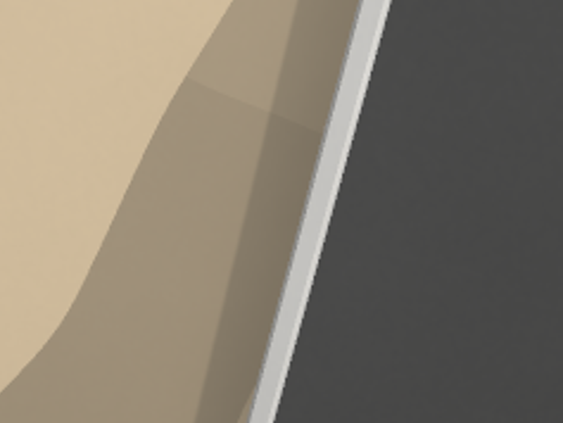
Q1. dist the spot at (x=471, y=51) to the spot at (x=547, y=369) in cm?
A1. 3

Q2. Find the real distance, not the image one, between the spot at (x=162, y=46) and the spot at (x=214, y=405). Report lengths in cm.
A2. 3.6

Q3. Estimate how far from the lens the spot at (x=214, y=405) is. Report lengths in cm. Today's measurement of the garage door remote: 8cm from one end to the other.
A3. 9.1

